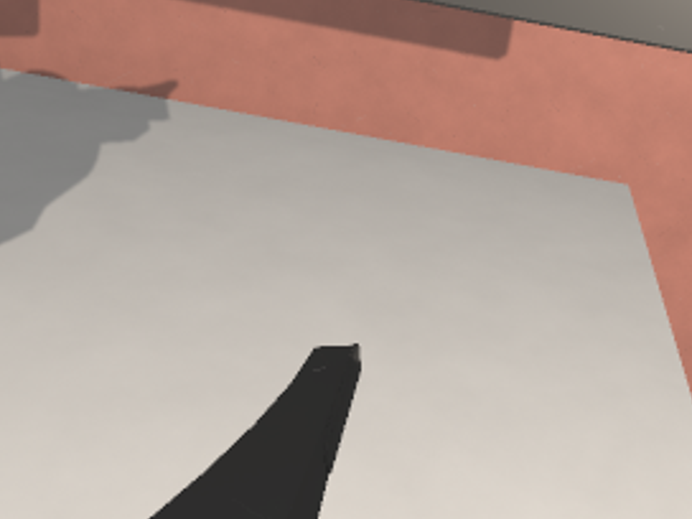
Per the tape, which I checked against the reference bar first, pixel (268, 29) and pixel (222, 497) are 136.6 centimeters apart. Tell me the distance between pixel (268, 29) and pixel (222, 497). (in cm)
136.6 centimeters
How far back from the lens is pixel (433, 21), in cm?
About 136.2 centimeters
